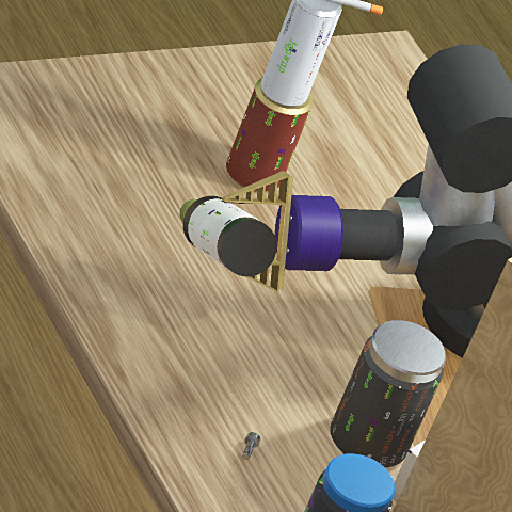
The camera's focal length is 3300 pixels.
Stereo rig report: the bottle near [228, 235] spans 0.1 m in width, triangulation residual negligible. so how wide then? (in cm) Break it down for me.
Actual span = 10.0 cm (from the question)
So the width is 10.0 cm.
